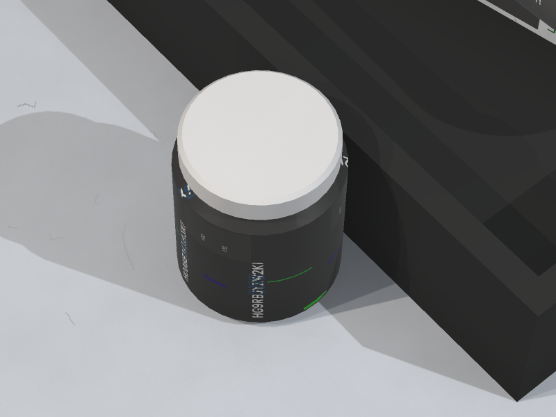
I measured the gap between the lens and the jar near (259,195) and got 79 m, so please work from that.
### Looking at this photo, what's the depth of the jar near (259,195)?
That 79 m doesn't fit this picture. I'd estimate 79 centimetres.

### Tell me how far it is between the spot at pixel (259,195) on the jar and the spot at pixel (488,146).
17 centimetres

